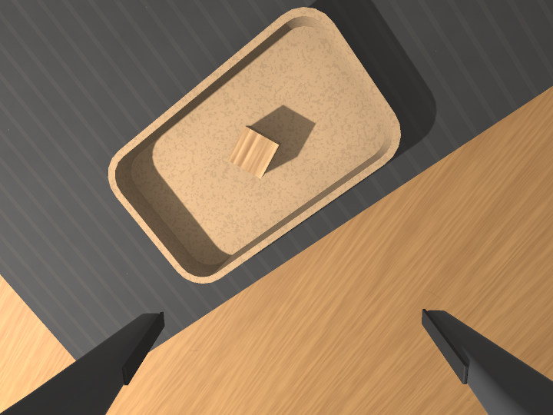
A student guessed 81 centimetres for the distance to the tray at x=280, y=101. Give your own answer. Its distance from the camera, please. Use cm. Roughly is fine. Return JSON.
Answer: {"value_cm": 37}
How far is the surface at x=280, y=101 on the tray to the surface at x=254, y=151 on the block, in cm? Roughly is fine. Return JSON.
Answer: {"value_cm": 6}
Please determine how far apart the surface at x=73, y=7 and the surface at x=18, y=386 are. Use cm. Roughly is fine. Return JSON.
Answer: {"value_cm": 45}
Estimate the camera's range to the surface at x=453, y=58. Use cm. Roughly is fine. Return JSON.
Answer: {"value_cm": 35}
